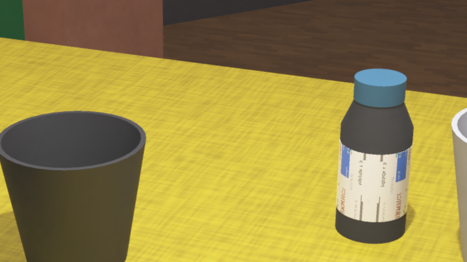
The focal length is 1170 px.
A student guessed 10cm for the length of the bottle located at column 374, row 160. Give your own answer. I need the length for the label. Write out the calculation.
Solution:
Depth ≈ 70.0 cm
Endpoints: (368, 243), (381, 69)
Size in pixels = √((381 − 368)² + (243 − 69)²) = 174 px
Physical size = depth × size in pixels ÷ focal length = 70.0 × 174 ÷ 1170 = 10.4 cm
